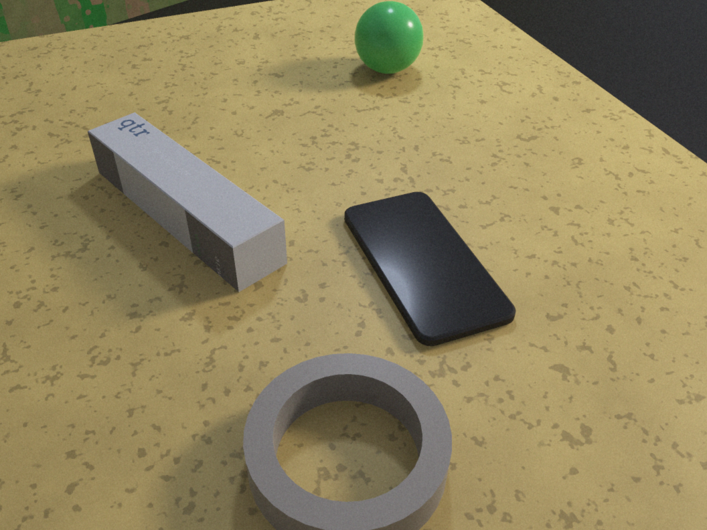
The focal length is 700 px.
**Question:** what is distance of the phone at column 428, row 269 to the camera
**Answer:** roughly 18.6 inches

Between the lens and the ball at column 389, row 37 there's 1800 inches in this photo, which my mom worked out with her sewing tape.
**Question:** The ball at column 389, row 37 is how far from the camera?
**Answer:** I think there's been a mix-up: it looks like 25.4 inches, not 1800 inches.

